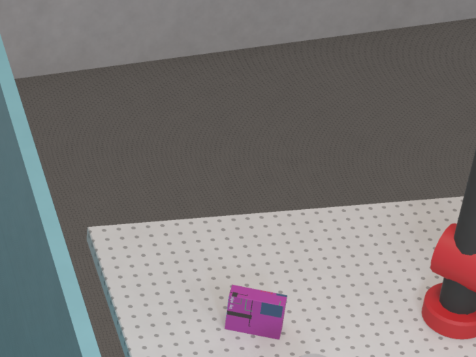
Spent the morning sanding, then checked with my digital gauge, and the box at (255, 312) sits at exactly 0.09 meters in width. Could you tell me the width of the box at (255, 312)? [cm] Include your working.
Real span = 9.0 cm (given)
There's nothing to calculate: the width is 9.0 cm.
